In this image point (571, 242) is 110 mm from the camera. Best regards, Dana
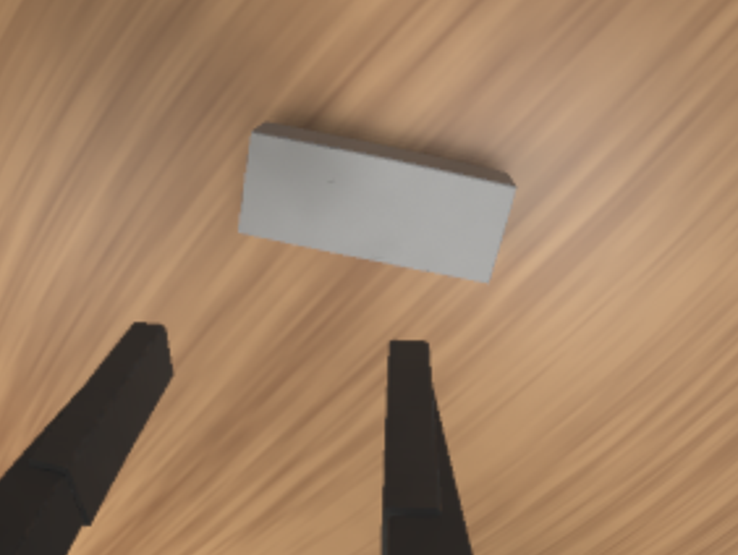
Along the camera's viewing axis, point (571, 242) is 110 mm out.
